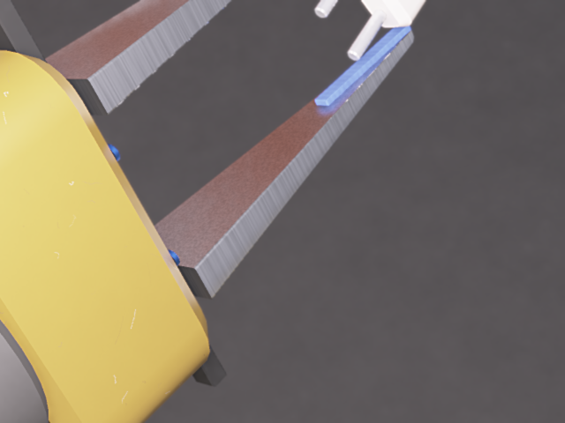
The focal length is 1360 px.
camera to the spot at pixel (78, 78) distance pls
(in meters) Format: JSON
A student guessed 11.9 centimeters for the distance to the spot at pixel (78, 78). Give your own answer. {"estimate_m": 0.34}
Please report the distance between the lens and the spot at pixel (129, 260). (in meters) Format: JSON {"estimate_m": 0.34}
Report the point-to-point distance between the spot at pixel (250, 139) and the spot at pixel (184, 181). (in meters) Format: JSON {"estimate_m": 0.107}
